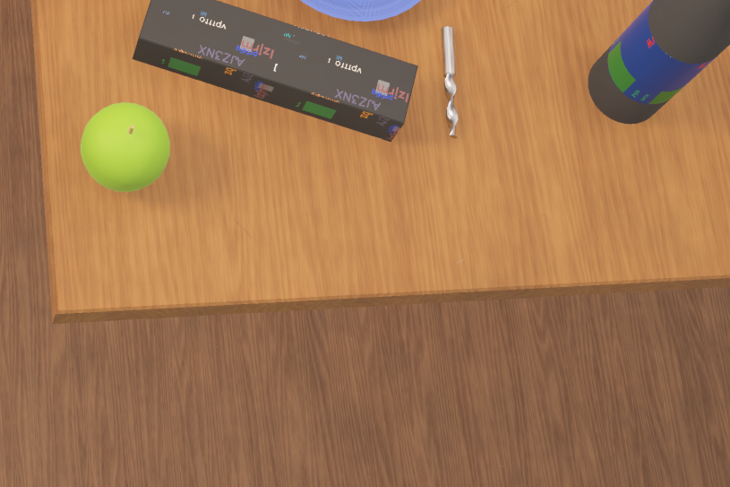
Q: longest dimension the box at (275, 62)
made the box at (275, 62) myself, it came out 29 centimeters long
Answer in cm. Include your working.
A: Physical size = 29.0 cm (as stated)
Answer: 29.0 cm
